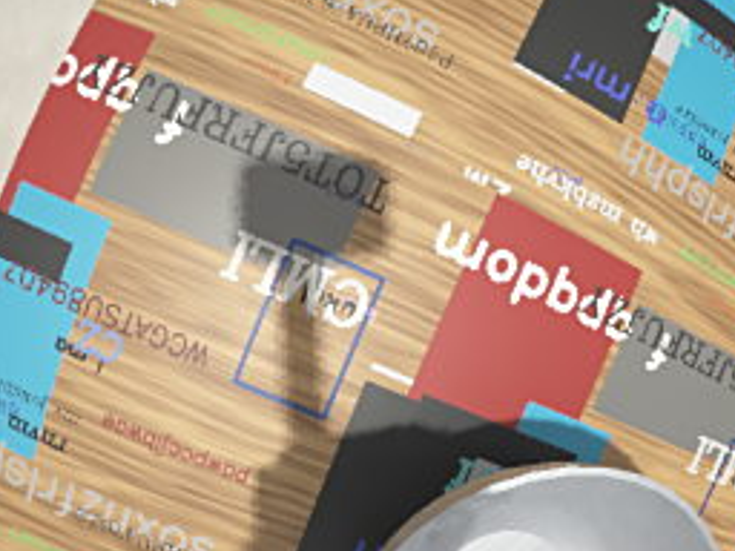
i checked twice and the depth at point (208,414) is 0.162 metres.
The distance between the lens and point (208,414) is 0.162 metres.
